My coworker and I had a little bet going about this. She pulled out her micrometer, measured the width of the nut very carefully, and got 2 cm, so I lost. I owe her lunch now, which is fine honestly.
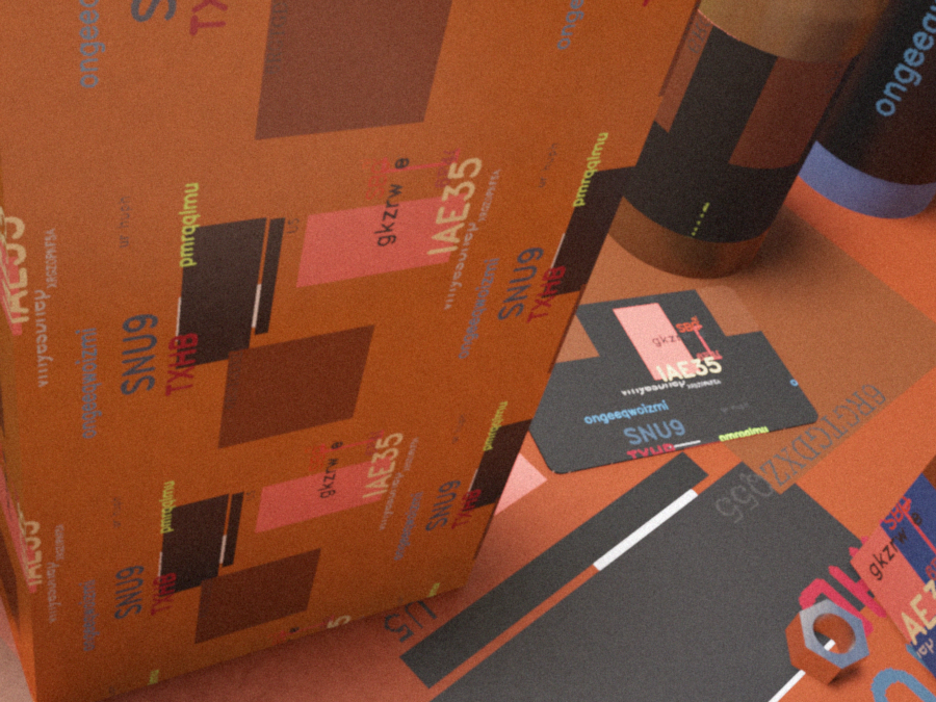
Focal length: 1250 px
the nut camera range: 34 cm.
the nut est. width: 2 cm.
